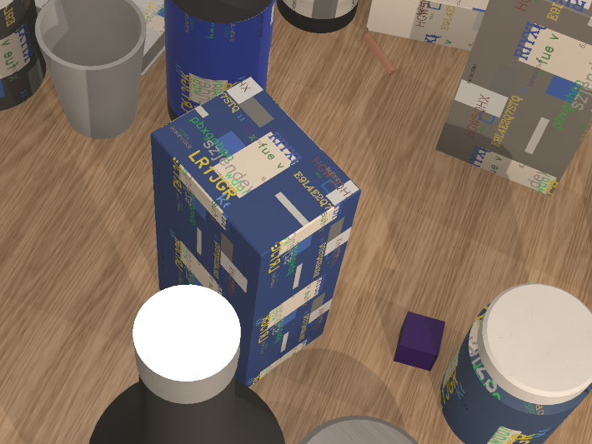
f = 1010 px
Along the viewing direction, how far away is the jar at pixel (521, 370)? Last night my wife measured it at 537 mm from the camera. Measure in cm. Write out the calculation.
Distance ~ 53.7 cm (your figure)
So the depth is 53.7 cm.
